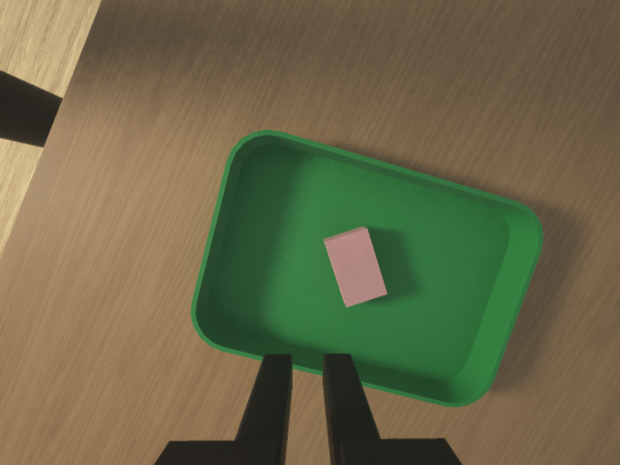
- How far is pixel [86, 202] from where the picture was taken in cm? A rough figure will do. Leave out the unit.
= 22
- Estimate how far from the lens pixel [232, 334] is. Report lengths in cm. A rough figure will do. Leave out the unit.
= 23
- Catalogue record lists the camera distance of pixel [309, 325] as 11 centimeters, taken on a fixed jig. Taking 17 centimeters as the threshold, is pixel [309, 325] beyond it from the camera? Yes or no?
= no
